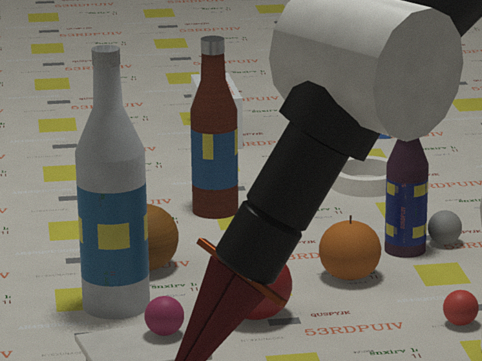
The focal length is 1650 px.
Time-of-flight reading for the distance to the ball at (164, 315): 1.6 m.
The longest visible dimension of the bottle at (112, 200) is 0.3 m.
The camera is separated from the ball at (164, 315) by 1.6 m.
